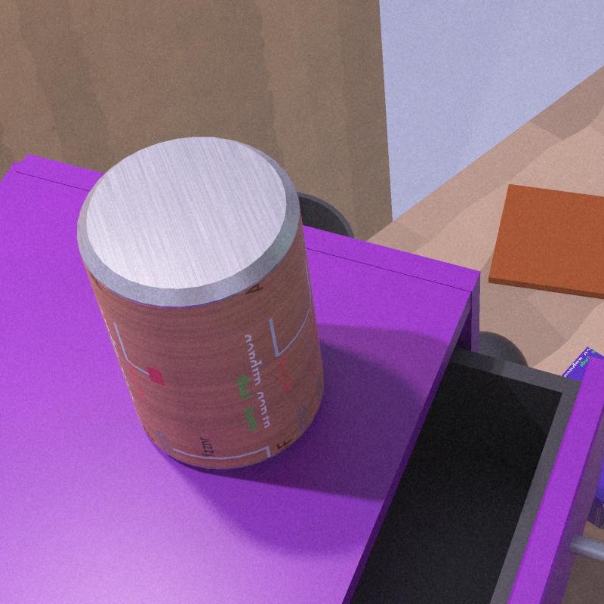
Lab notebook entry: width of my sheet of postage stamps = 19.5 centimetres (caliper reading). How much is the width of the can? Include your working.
Depth ~ 46.1 cm
Edge pixels: (110, 337), (308, 267)
Size in the image = sqrt((308 - 110)**2 + (337 - 267)**2) = 210 px
Focal length ~ 1350 px
Actual size = depth * size in the image / focal length = 46.1 * 210 / 1350 = 7.2 cm
